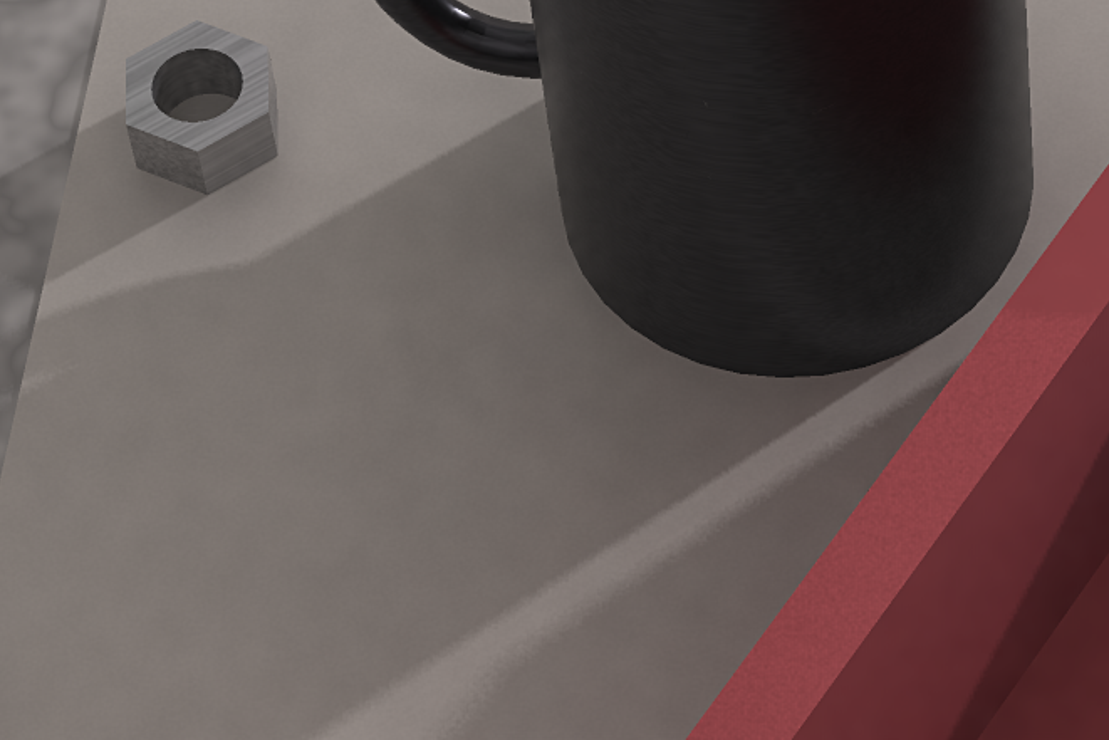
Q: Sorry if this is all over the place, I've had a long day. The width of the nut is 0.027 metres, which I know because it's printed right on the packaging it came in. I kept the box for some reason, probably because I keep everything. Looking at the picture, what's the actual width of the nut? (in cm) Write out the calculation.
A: Real span: about 2.7 cm (your figure)
So the width is 2.7 cm.
